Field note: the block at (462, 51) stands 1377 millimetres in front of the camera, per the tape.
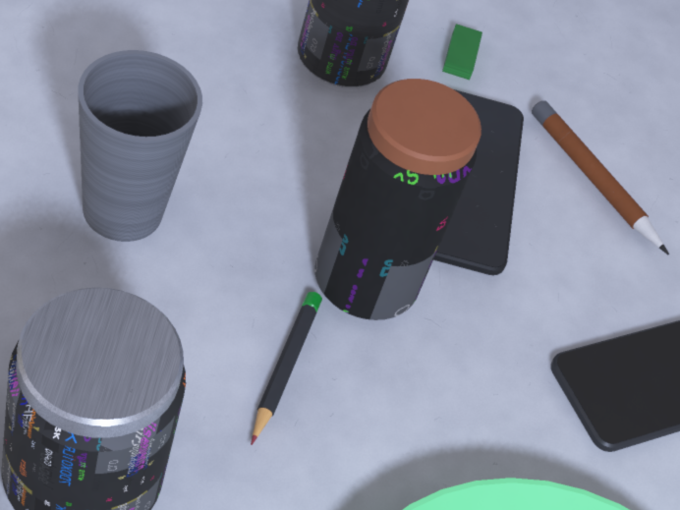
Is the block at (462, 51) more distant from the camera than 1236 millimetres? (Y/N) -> Y.
